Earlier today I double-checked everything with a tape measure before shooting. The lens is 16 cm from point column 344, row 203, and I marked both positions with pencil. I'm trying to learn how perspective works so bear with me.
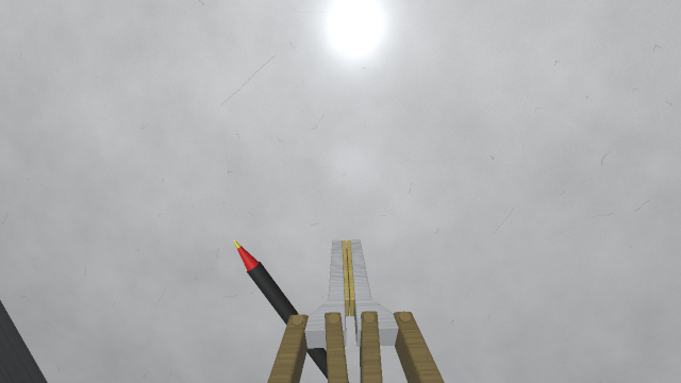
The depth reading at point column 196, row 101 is 16 cm.
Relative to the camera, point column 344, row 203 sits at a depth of 16 cm.
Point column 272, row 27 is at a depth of 14 cm.
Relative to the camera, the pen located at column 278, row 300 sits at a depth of 17 cm.
